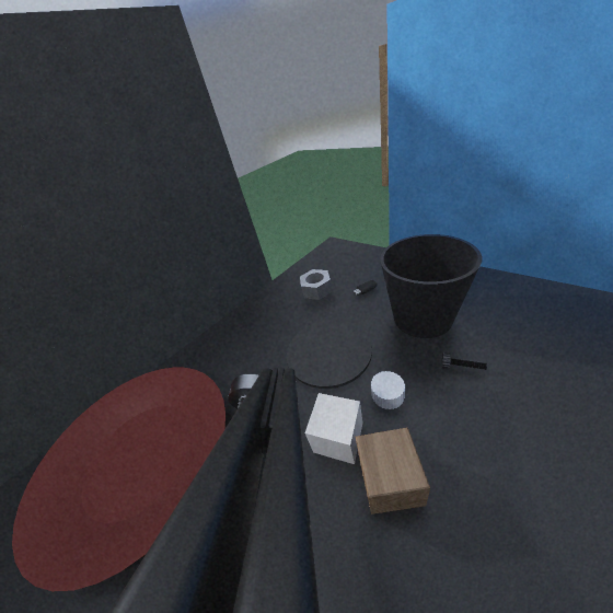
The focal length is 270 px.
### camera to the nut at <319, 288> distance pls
0.348 m

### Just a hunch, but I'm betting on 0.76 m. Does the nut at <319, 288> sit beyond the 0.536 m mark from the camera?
no

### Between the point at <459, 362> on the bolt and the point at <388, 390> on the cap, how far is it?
0.07 m

